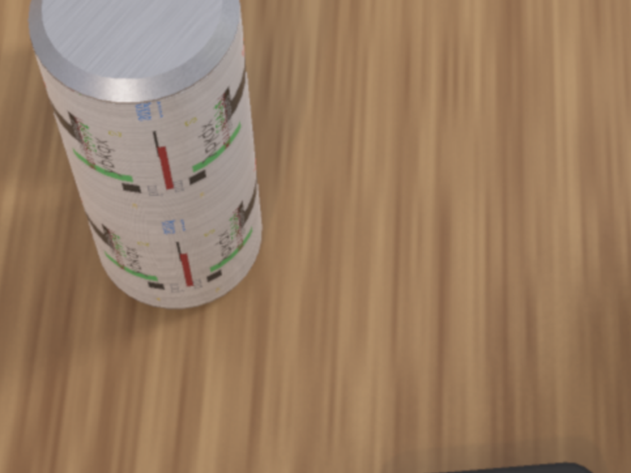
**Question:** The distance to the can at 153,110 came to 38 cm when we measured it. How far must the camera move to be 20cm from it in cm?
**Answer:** That would be 18cm.

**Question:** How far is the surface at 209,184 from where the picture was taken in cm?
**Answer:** 42.5cm.

